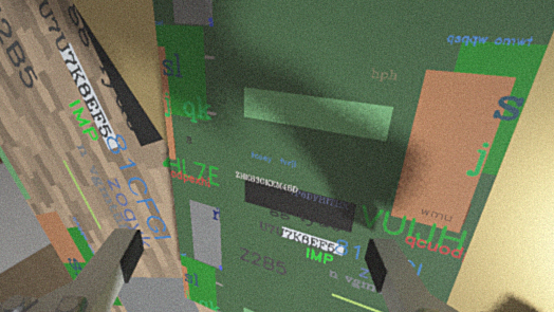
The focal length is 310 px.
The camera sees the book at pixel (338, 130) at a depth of 122 mm.
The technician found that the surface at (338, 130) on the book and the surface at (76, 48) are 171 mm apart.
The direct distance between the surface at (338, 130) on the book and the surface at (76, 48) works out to 171 mm.
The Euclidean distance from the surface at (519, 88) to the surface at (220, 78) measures 104 mm.
